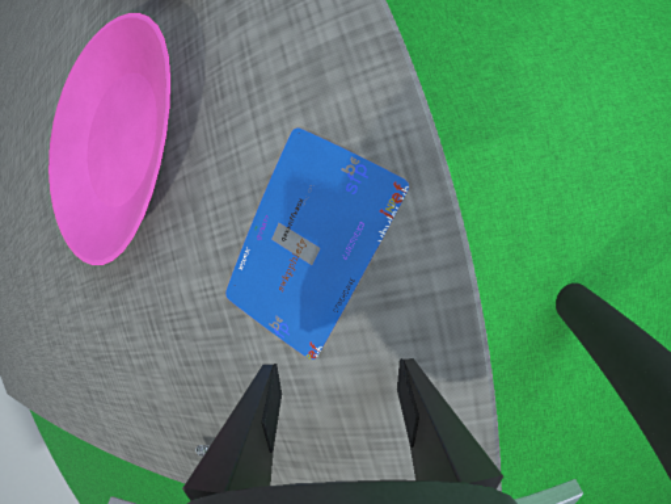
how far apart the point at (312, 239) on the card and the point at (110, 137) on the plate 15.9 cm
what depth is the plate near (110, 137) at 17.7 cm
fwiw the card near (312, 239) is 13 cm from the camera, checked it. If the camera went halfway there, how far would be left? 6.5 cm
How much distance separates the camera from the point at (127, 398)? 20.6 cm
